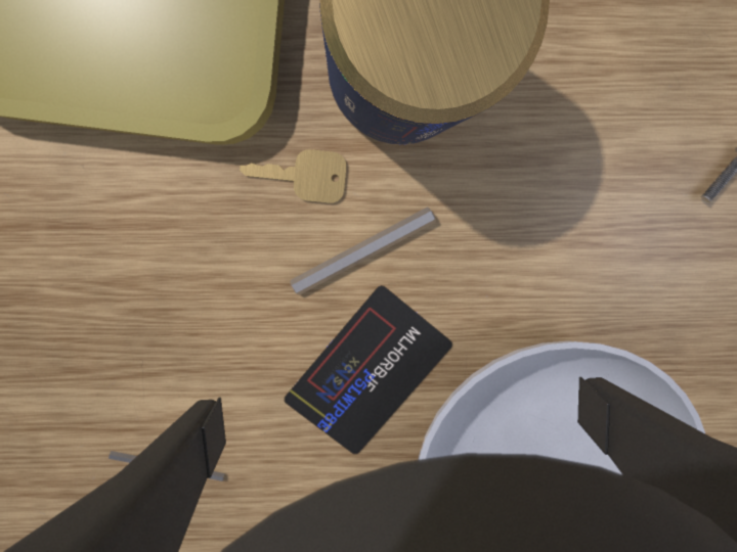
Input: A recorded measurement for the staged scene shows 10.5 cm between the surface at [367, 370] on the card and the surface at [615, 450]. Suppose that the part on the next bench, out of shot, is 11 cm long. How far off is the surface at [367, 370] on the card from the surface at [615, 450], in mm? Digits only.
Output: 105
